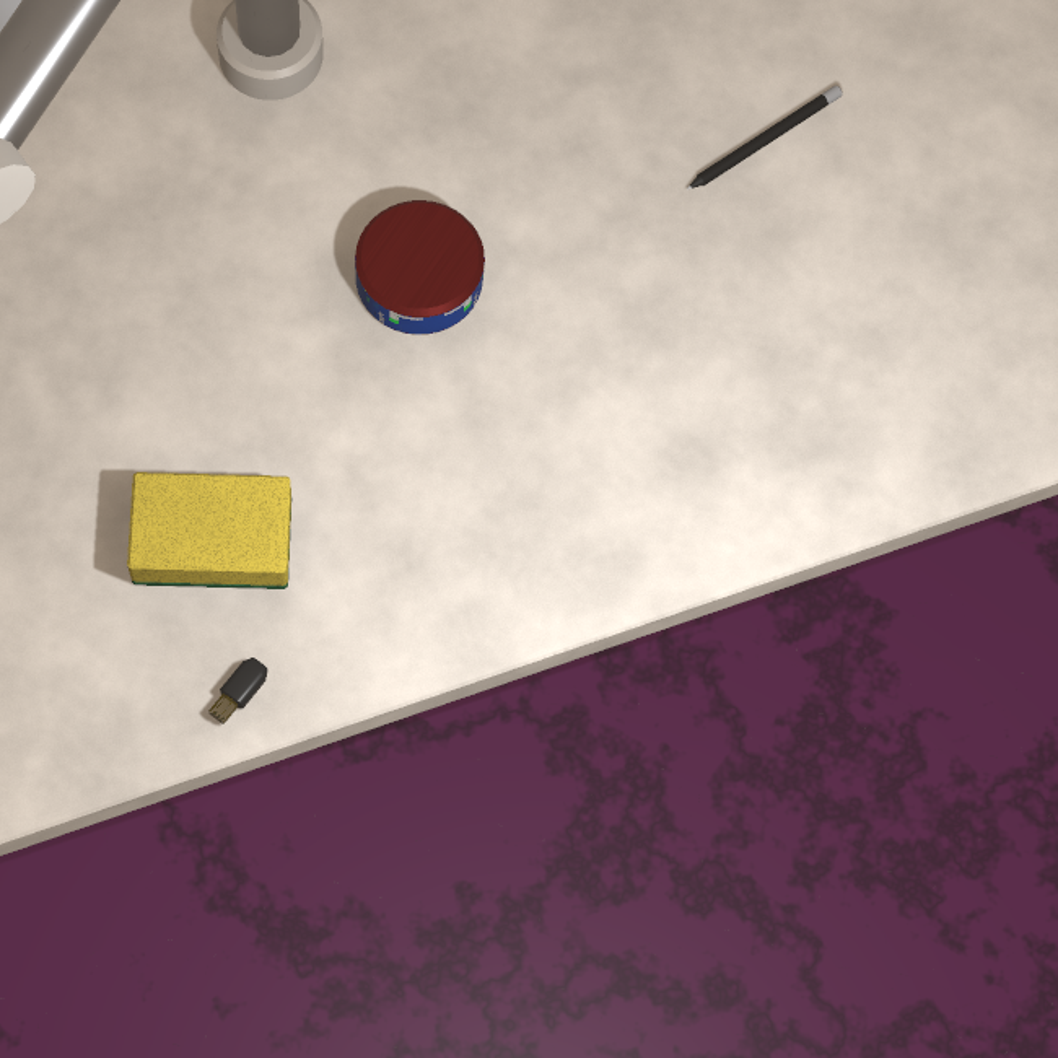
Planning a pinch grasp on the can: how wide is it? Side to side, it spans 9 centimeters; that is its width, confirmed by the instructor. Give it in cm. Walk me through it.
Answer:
Actual size: about 9.0 cm (given)
No estimate is needed, so the answer is 9.0 cm.
